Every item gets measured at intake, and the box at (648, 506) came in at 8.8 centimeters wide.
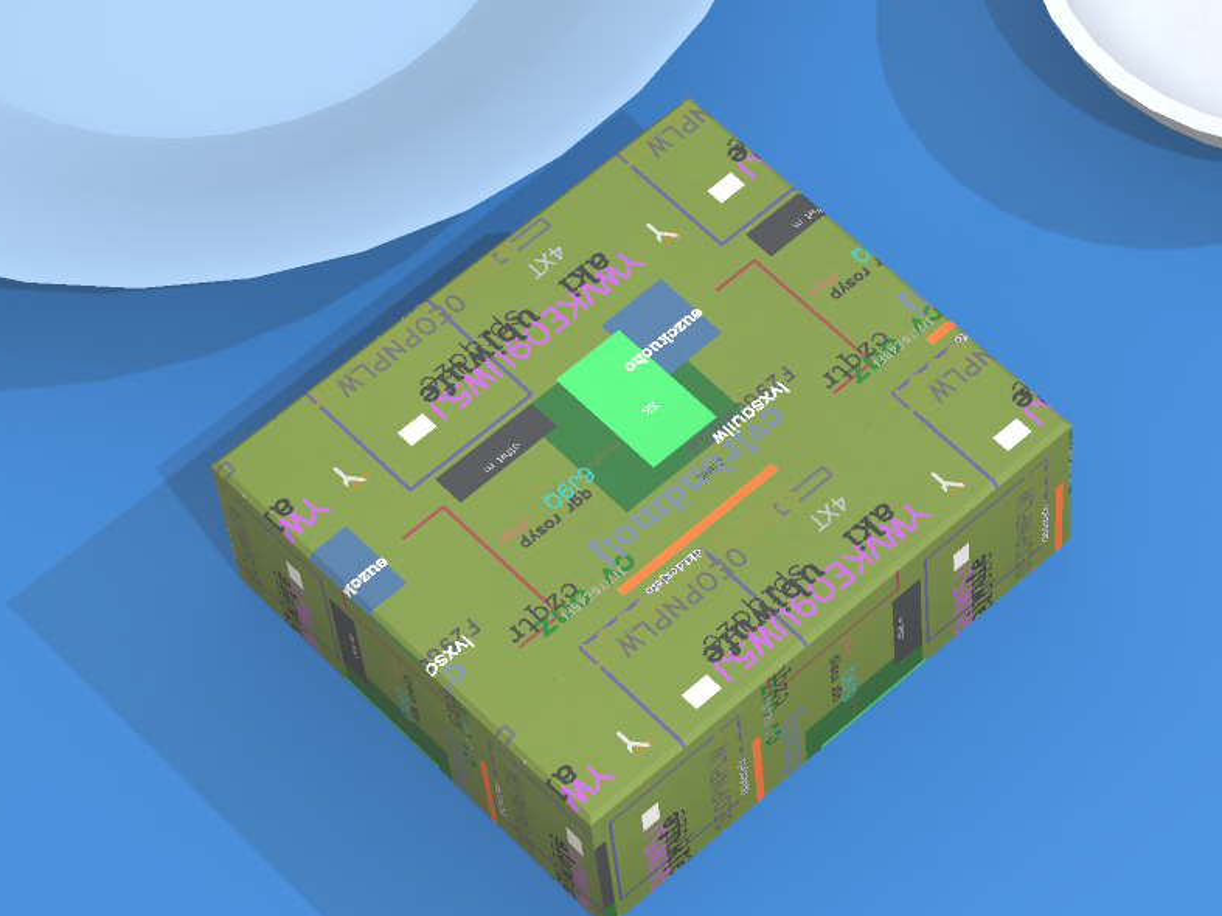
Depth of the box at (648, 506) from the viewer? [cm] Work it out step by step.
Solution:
True size ≈ 8.8 cm, as given
Opposite edges: (386, 716), (902, 281)
Size in pixels = √((902 - 386)² + (716 - 281)²) = 675 px
Focal length ≈ 4930 px
Distance from the camera = focal length · true size / size in pixels = 4930 · 8.8 / 675 = 64.3 cm
